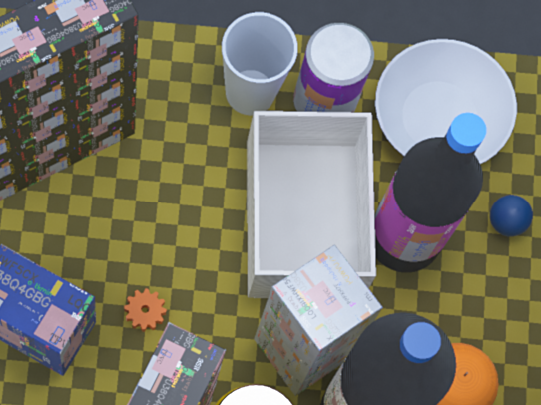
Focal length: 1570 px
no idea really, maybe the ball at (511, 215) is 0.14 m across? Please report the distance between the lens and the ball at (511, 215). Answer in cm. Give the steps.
True span ≈ 4.1 cm
Endpoints: (490, 215), (532, 215)
Apparent span = 532 − 490 = 42 px
Depth = focal length × true span / apparent span = 1570 × 4.1 / 42 = 153.3 cm
